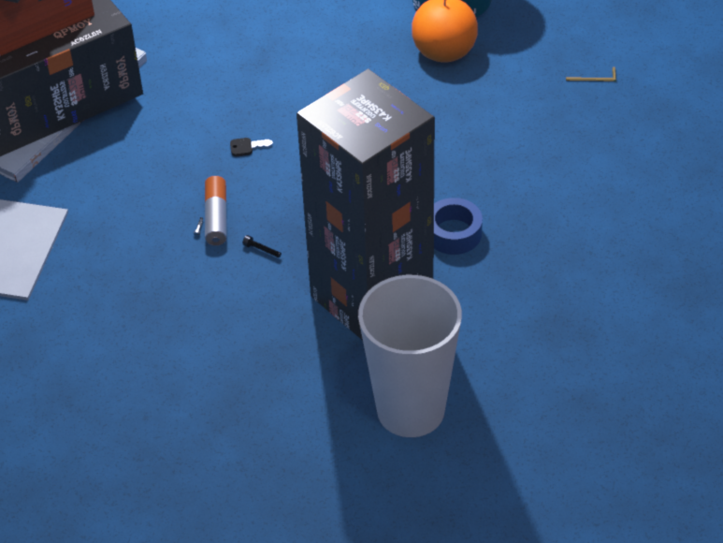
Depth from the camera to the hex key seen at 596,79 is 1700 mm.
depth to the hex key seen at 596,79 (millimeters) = 1700
